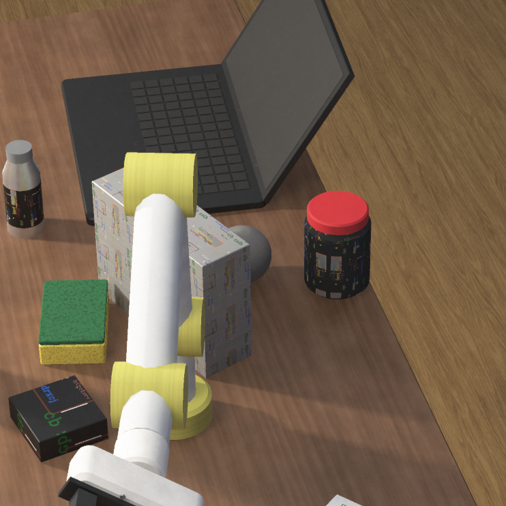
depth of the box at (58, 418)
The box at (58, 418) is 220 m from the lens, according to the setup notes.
About 220 cm, going by the photo. Is 220 m a typo?
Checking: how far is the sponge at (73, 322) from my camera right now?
Estimated at 232 cm.
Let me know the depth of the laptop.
It's about 270 cm away.
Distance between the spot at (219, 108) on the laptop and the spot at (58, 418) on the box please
Around 63 cm.
